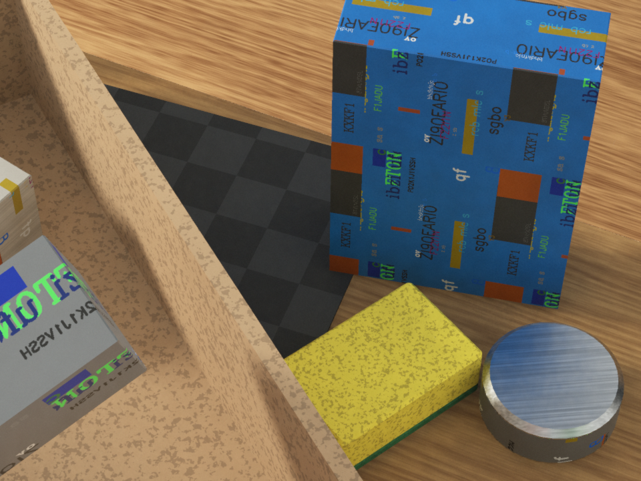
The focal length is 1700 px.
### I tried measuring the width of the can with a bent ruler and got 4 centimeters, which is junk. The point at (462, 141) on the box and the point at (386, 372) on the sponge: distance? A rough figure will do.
14 centimeters.

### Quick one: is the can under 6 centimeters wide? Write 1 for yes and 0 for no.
0

